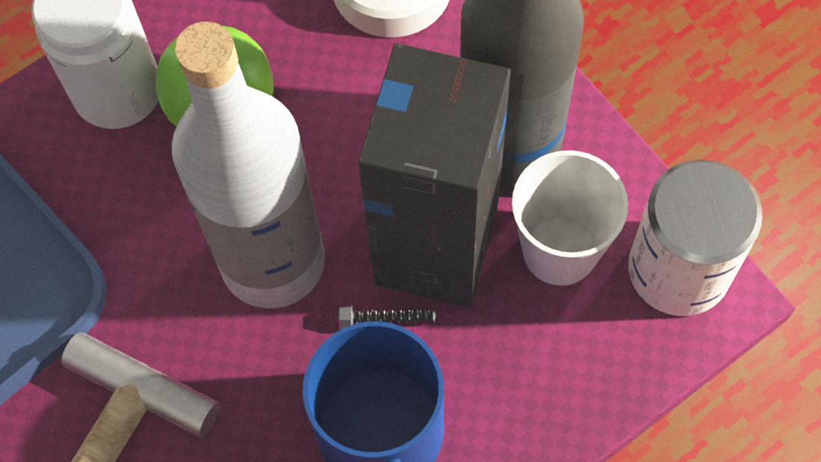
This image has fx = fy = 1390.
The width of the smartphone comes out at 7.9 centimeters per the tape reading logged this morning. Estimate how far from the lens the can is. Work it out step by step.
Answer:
Real size ≈ 7.1 cm
Edges: (643, 213), (742, 262)
Size in pixels = √((742 − 643)² + (262 − 213)²) = 110 px
Depth = focal length × real size / size in pixels = 1390 × 7.1 / 110 = 89.7 cm
